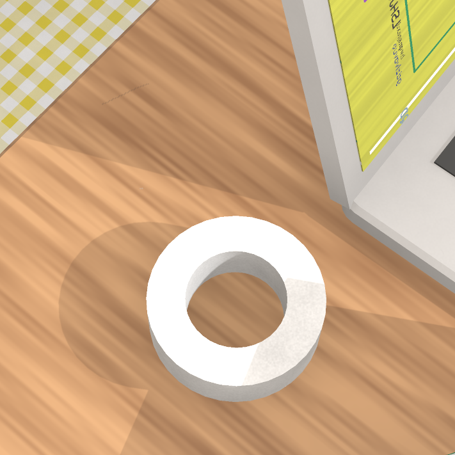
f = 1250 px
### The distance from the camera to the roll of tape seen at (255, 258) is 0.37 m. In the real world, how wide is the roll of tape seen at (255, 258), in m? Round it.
0.05

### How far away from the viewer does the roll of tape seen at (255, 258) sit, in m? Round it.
0.37

